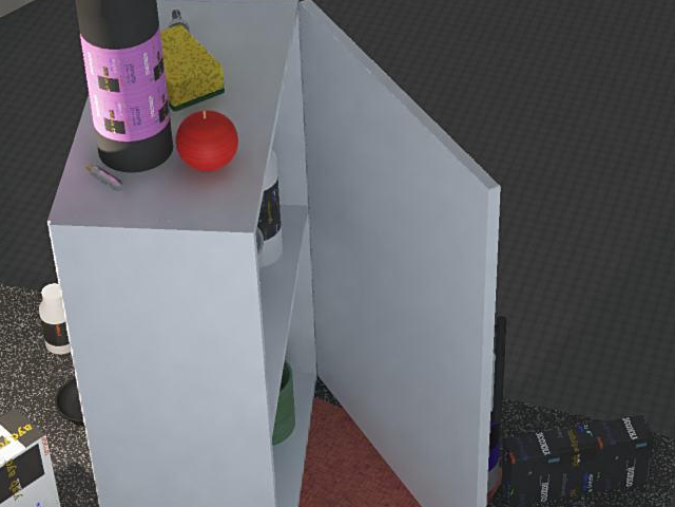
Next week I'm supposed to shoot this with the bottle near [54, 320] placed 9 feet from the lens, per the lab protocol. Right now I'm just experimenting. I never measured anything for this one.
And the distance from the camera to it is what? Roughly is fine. The bottle near [54, 320] is at a depth of 8 feet.
